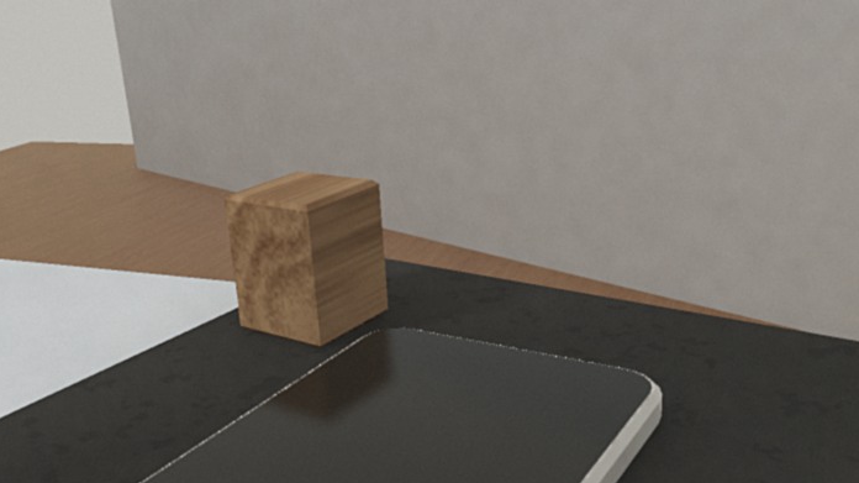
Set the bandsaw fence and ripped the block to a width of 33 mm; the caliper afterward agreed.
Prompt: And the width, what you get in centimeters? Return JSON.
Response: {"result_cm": 3.3}

